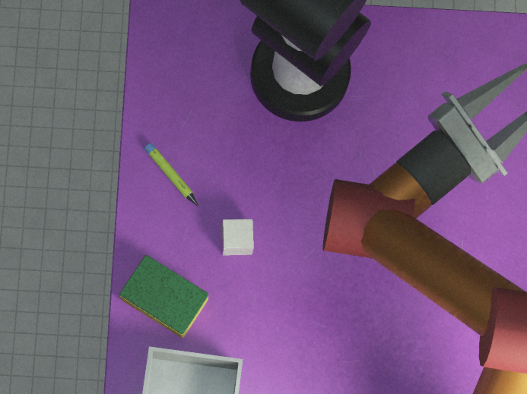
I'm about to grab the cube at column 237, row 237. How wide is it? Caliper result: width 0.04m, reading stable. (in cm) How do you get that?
Physical size ≈ 4.0 cm (your figure)
So the width is 4.0 cm.
